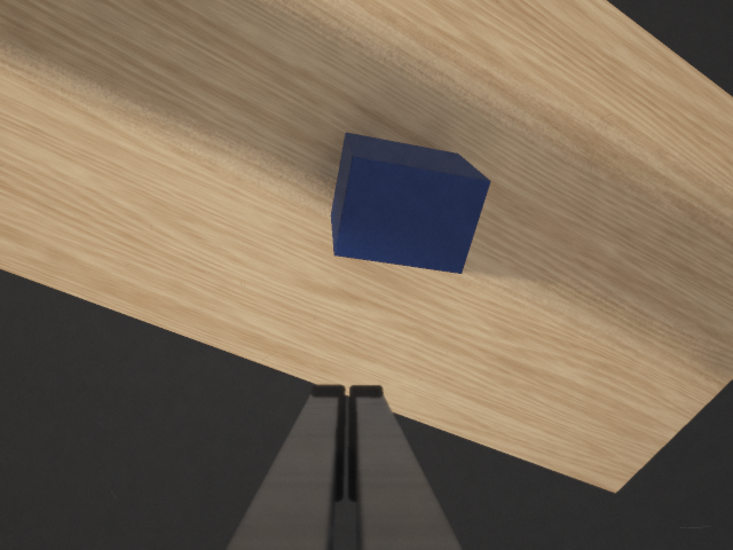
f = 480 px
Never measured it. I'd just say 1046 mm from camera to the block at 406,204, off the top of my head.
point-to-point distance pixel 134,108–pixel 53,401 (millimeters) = 199
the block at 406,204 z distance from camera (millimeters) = 213
